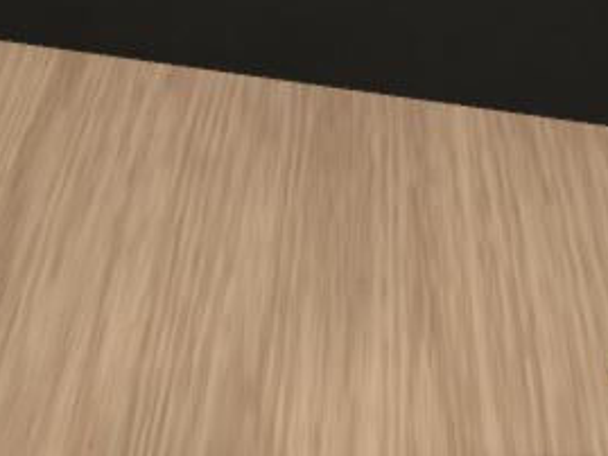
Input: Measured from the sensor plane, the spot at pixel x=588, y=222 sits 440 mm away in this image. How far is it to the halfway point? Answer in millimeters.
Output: It works out to 220 mm.
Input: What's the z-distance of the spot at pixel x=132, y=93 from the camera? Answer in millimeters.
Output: Depth: 444 mm.
